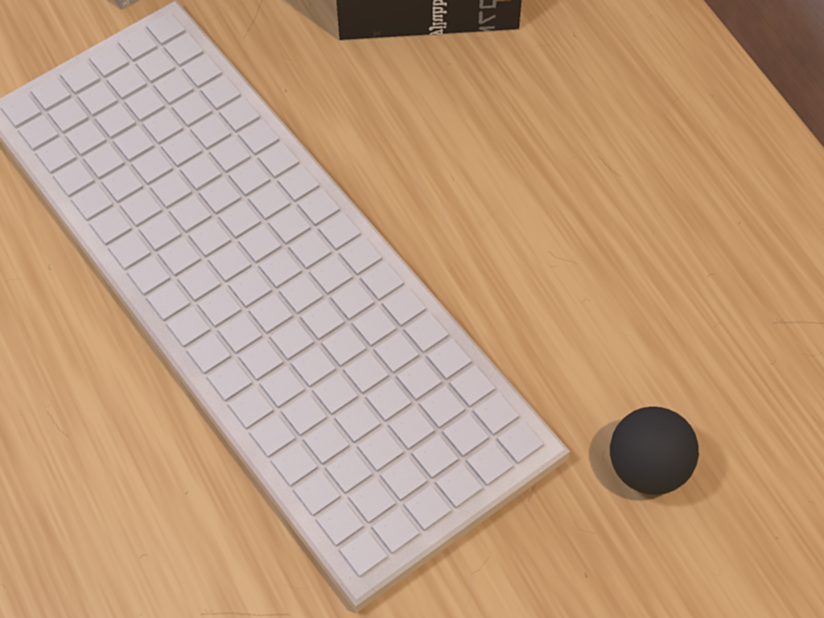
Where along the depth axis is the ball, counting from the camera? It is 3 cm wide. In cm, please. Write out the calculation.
Physical span ≈ 3.0 cm (from the question)
Endpoints: (610, 450), (698, 450)
Apparent span = 698 − 610 = 88 px
Focal length ≈ 1510 px
Depth = focal length × physical span ÷ apparent span = 1510 × 3.0 ÷ 88 = 51.5 cm
